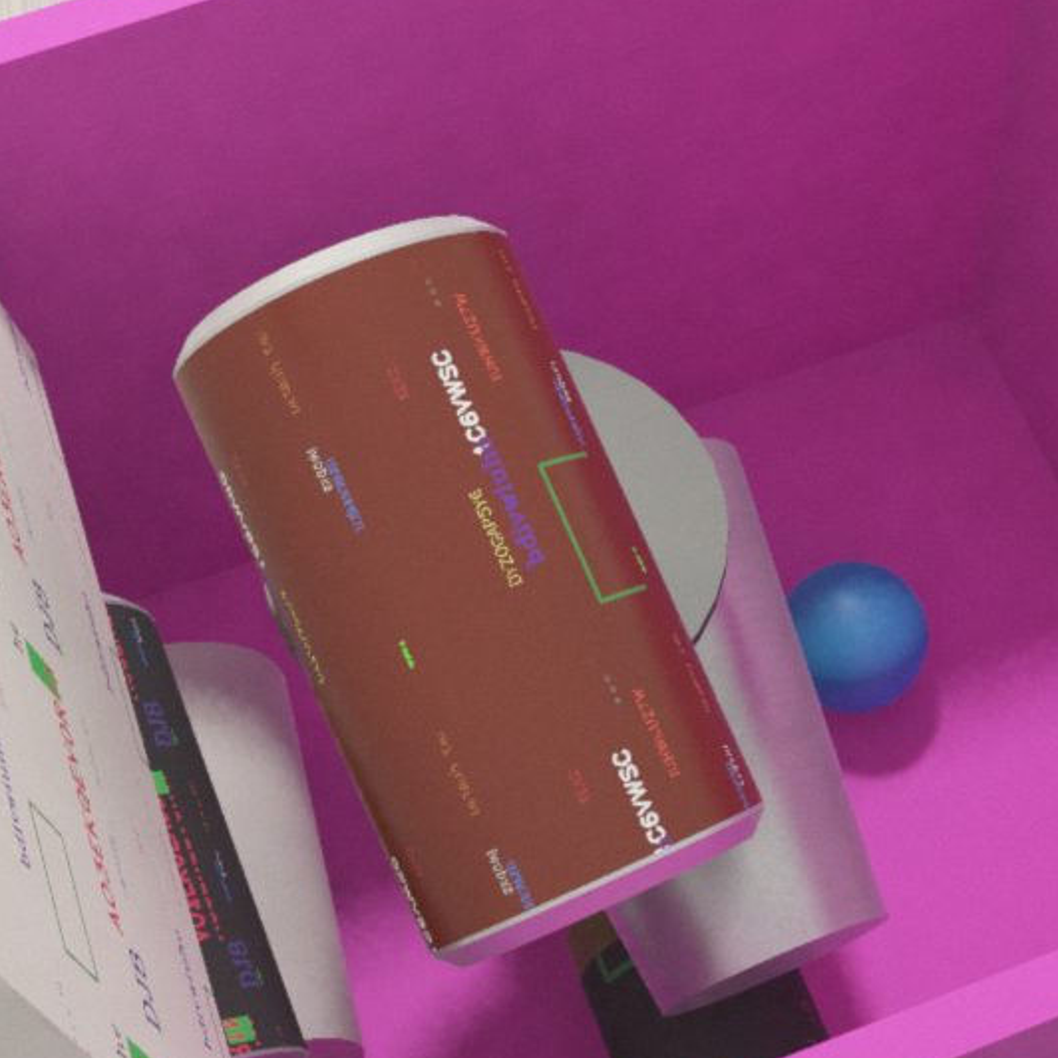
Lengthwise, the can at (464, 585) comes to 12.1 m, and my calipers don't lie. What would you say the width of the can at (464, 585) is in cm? 6.4 cm
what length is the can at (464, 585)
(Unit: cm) 12.1 m can't be right. It looks like about 12.1 cm.
